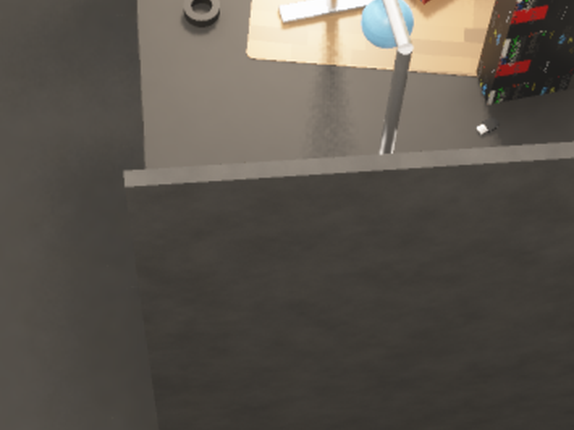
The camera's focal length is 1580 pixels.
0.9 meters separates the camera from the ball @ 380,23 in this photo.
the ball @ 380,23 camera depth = 0.9 meters
